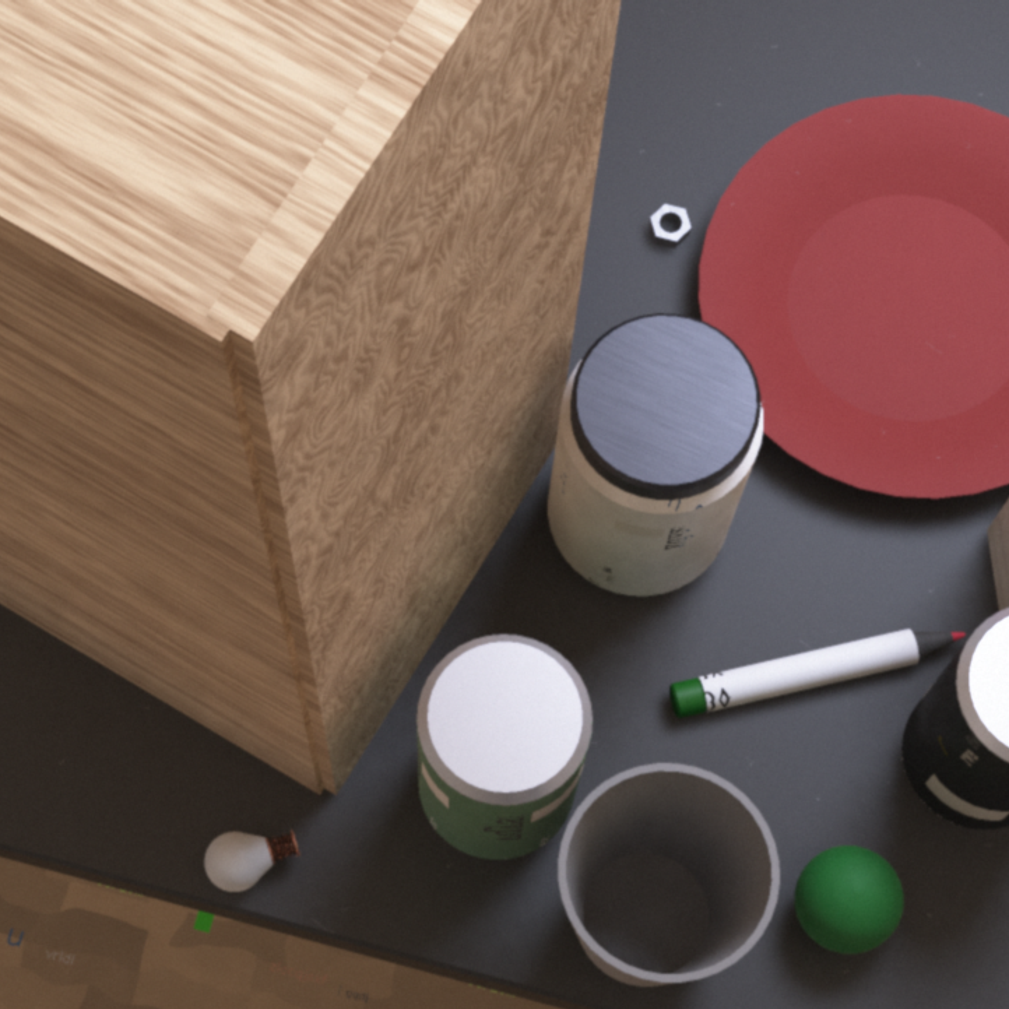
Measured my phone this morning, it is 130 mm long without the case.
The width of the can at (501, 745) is 63 mm.
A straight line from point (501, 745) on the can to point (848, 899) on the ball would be 167 mm long.
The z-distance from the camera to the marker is 1037 mm.
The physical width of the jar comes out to 76 mm.
